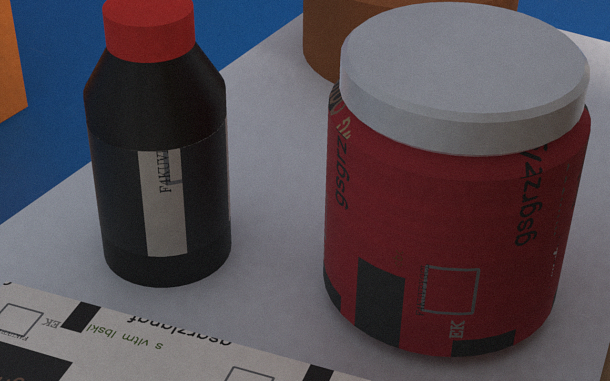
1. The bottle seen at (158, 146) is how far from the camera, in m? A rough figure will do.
approximately 0.34 meters
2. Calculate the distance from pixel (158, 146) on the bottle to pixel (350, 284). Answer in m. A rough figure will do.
approximately 0.08 meters
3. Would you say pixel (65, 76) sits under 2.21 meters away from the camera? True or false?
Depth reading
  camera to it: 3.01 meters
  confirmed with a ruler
false
